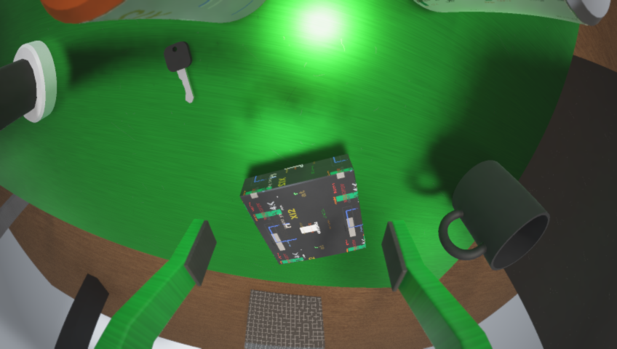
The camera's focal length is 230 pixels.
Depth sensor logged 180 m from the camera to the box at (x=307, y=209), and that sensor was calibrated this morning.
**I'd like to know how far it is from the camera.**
It looks closer to 185 millimeters, so I'd double-check that 180 m.

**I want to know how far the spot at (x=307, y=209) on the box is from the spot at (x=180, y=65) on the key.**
147 millimeters.

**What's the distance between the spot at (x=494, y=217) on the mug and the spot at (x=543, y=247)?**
412 millimeters.

